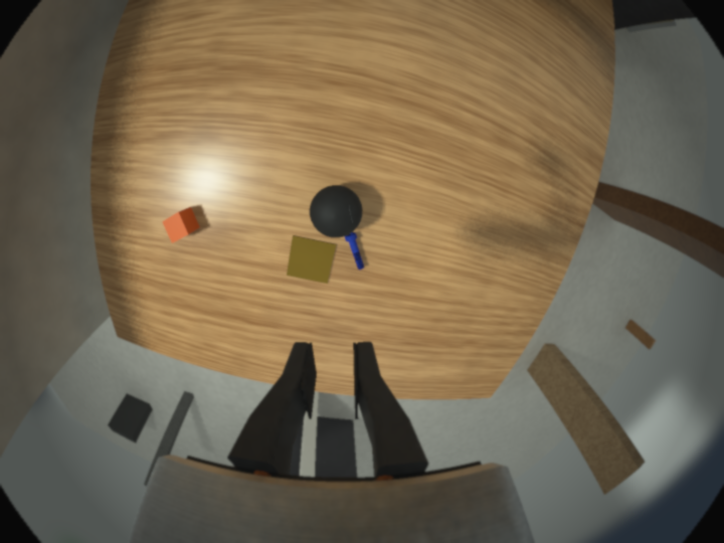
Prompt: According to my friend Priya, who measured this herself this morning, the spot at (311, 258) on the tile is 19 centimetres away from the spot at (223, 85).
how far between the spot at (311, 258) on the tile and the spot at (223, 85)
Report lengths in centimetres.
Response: 19

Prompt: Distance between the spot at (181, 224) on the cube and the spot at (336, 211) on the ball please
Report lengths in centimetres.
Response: 14.9

